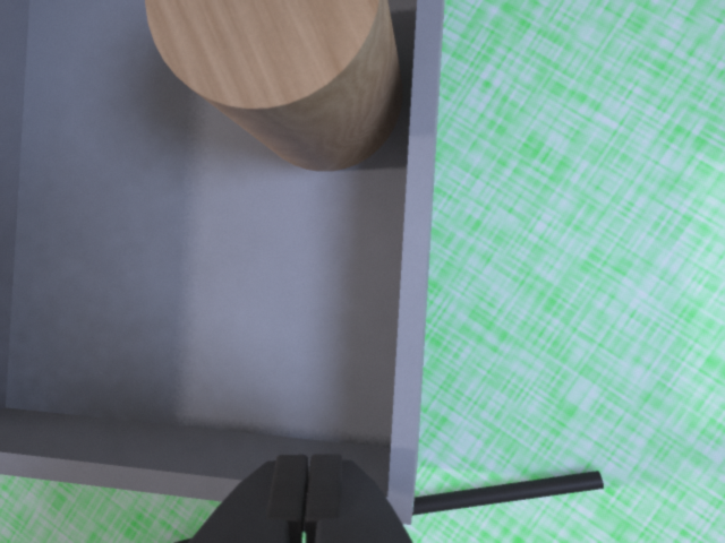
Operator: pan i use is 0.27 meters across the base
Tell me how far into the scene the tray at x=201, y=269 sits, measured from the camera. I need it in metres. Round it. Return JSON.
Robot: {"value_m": 0.18}
